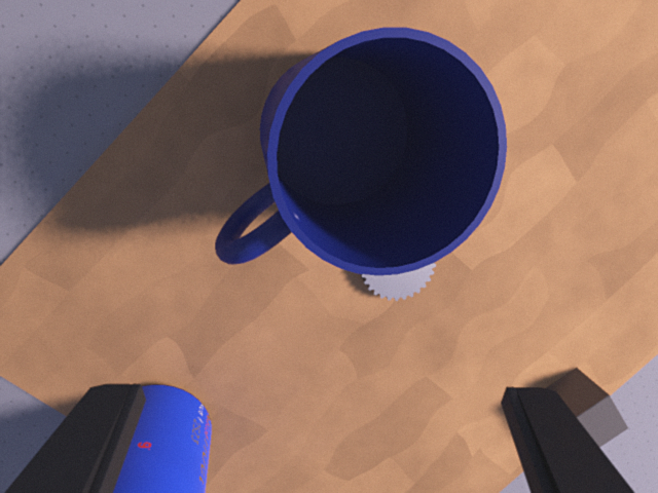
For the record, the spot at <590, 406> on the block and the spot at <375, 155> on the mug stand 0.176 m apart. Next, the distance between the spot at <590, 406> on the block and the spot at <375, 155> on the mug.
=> 0.176 m
